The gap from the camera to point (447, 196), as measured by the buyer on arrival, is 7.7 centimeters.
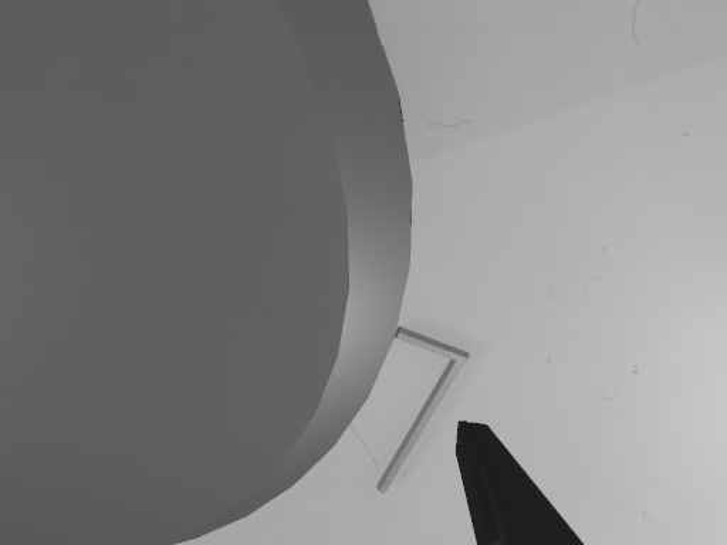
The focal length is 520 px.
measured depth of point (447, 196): 7.7 centimeters
